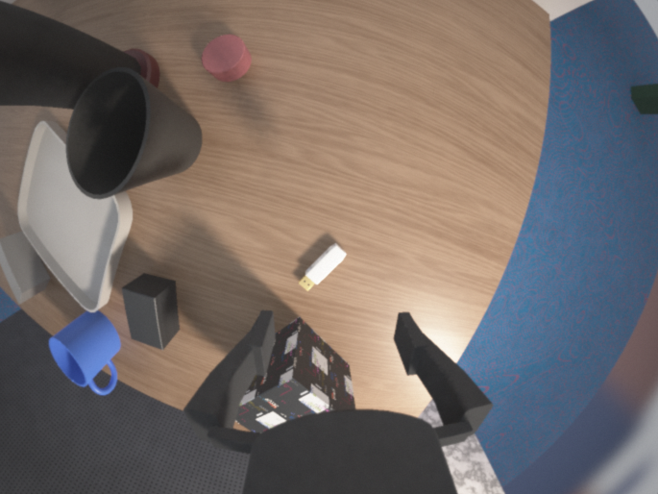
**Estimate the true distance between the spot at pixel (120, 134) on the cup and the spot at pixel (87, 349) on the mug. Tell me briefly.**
Somewhere around 26.1 cm.

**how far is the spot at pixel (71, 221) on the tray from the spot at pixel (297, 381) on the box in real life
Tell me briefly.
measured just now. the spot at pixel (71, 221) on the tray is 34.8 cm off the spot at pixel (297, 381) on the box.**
That's given as 34.8 cm.

